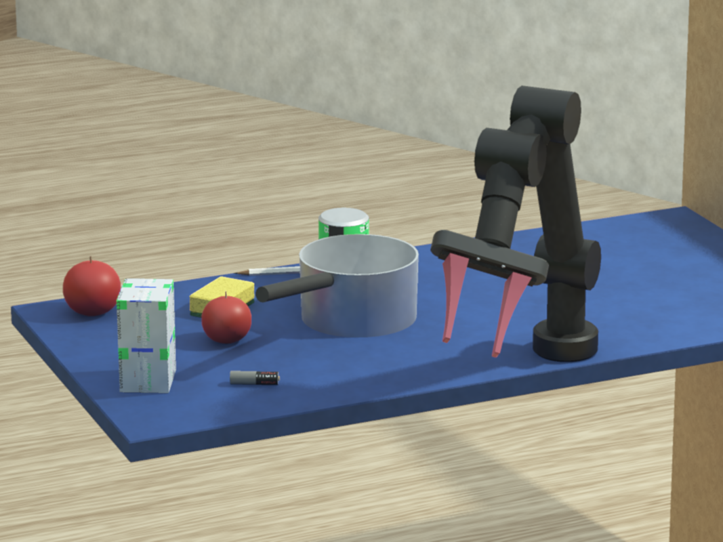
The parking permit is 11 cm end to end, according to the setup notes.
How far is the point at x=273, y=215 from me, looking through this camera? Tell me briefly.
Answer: The depth is 658 cm.
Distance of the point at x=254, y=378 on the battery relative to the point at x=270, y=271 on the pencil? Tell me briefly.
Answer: Just about 43 cm.
